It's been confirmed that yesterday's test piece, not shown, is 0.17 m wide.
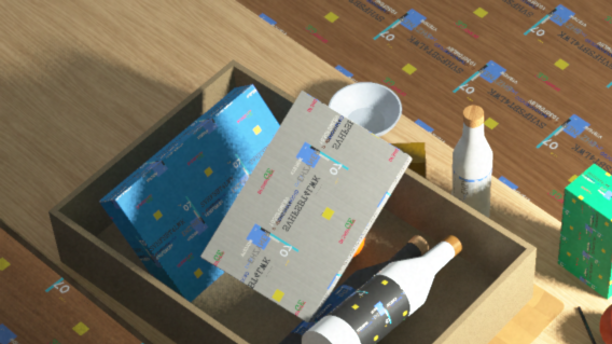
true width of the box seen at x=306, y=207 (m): 0.18
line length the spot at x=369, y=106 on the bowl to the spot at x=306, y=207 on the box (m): 0.45
